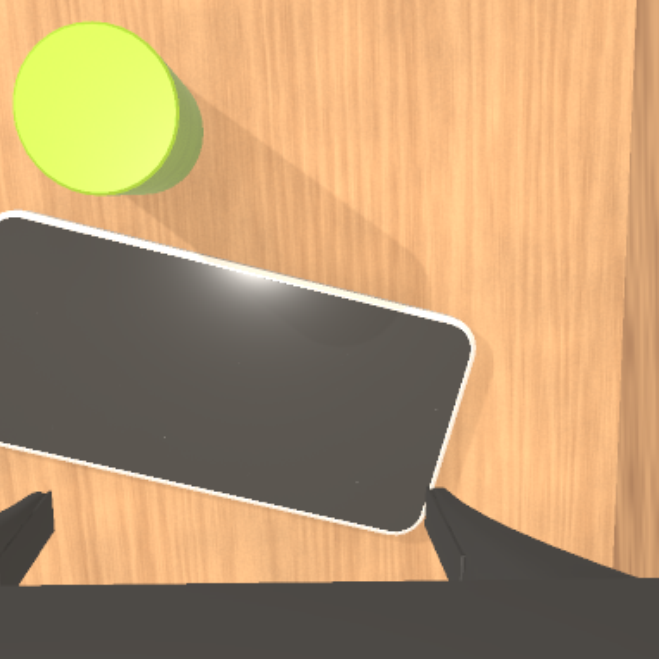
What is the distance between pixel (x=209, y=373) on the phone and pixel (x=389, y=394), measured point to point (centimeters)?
About 5.7 cm
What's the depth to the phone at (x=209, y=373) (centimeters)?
About 24 cm
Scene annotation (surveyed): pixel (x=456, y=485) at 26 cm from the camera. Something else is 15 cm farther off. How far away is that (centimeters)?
41 cm
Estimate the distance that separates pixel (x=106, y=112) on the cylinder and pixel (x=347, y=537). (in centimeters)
About 15.9 cm
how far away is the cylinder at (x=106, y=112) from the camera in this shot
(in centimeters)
About 17.3 cm
